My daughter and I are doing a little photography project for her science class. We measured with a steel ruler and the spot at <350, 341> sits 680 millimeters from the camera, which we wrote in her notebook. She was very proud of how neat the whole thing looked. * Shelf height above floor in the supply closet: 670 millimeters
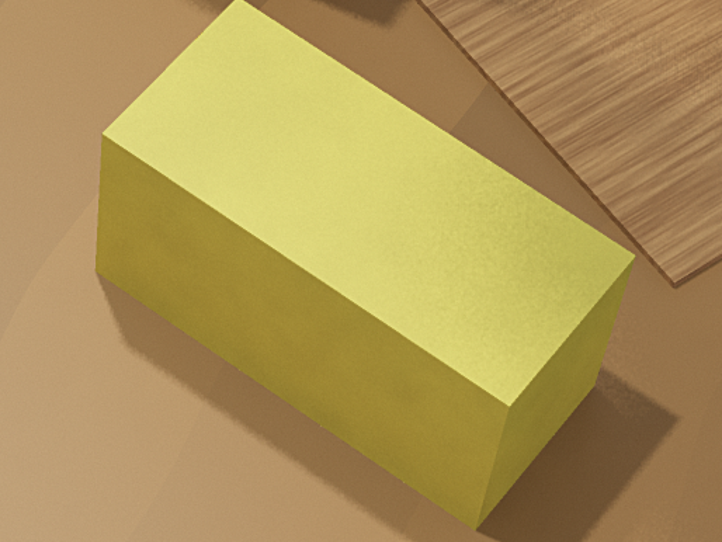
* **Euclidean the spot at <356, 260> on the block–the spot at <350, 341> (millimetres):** 19
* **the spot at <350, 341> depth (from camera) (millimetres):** 680
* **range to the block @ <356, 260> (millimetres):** 673
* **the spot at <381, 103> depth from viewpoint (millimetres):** 697
